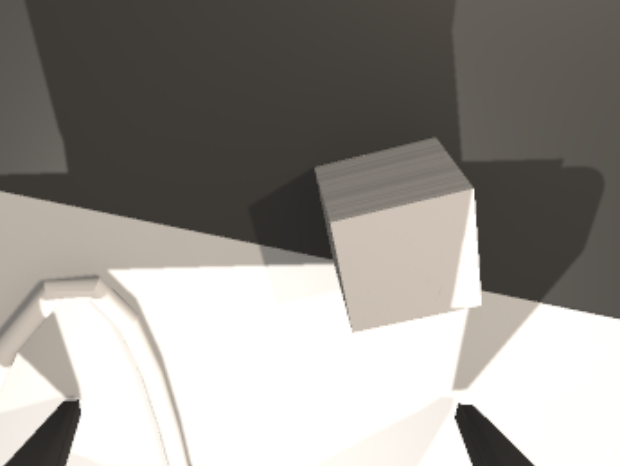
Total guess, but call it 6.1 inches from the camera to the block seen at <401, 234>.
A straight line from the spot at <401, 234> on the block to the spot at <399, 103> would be 1.2 inches long.
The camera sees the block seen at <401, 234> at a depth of 4.8 inches.
